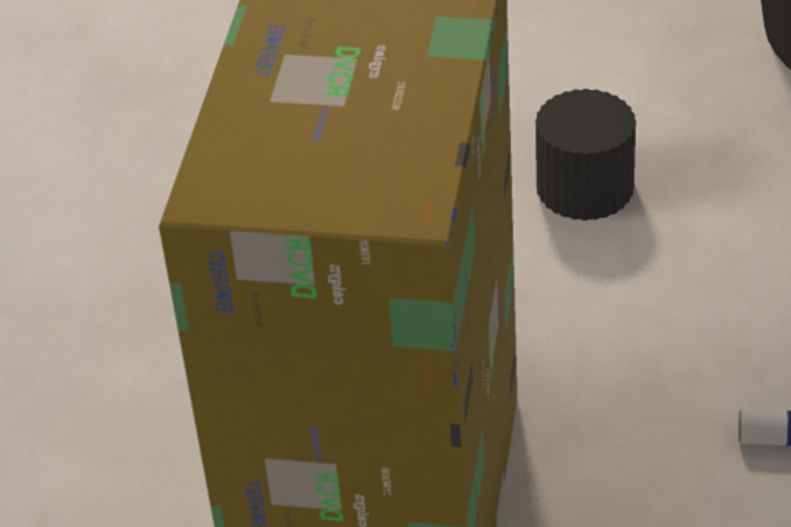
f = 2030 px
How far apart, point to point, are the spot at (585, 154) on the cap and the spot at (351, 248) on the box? 23 centimeters
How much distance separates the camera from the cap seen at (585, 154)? 66.7 centimeters
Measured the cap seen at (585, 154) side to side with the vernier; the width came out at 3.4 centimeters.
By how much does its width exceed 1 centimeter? 2.4 centimeters
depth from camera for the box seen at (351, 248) 45.9 centimeters
